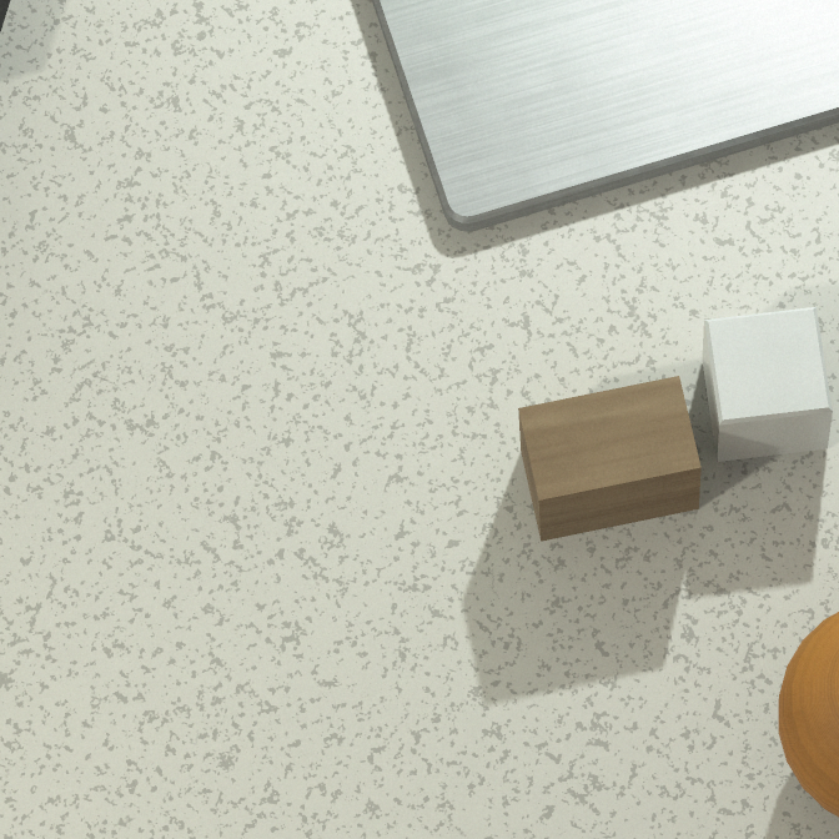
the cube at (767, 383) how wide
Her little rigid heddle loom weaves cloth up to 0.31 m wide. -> 0.04 m
